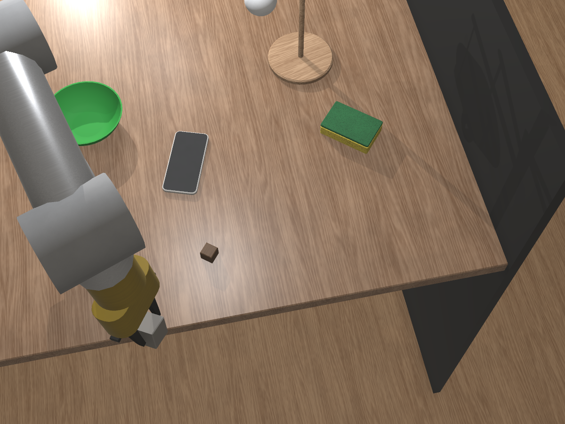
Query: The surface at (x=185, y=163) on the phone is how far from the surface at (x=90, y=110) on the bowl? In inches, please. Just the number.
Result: 9.8
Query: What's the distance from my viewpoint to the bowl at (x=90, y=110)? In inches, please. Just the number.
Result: 62.2
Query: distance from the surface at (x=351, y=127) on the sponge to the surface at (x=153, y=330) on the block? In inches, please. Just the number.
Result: 25.5
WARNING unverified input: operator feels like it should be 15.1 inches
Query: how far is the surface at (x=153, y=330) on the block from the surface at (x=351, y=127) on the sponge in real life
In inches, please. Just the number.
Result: 25.5
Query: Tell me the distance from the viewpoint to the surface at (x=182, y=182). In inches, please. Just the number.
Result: 58.6
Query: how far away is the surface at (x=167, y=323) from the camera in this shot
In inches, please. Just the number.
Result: 53.2
